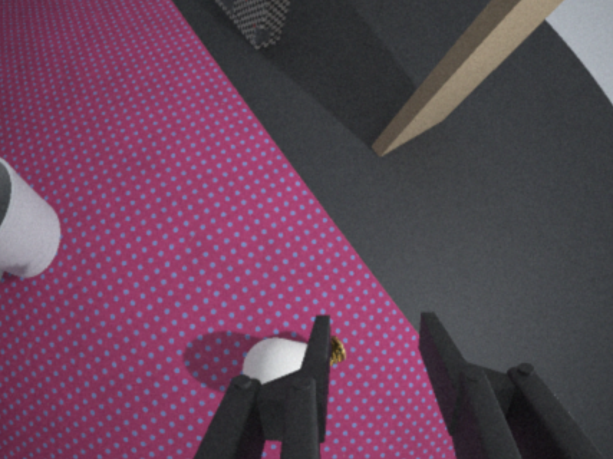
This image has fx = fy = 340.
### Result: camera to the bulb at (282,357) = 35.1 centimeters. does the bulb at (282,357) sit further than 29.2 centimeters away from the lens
yes

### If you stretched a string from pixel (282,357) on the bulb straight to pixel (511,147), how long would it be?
264.7 centimeters

